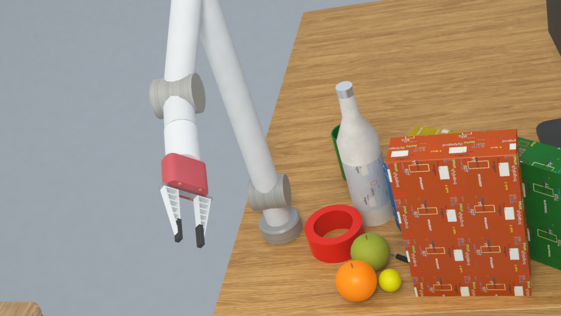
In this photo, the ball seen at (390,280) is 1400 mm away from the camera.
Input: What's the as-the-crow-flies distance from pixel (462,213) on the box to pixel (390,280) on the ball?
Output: It comes to 209 mm.
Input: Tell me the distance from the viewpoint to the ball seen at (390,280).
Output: The depth is 1400 mm.
